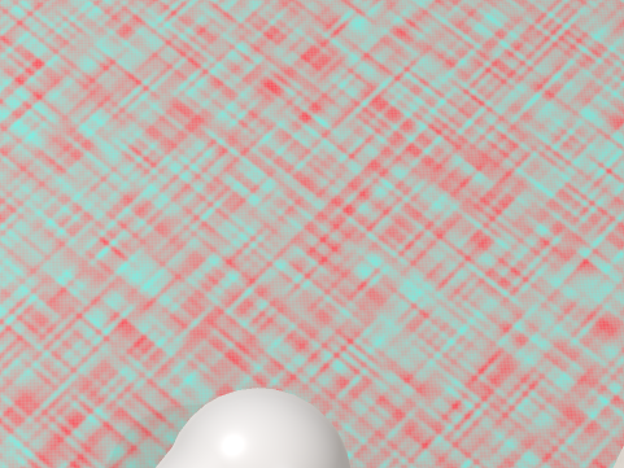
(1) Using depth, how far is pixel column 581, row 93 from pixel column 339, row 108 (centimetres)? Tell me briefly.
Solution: I get 3.8 cm.
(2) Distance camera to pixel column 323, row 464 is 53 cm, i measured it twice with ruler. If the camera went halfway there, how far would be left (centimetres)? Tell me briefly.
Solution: Going by the figure you gave, it's 26.5 cm.
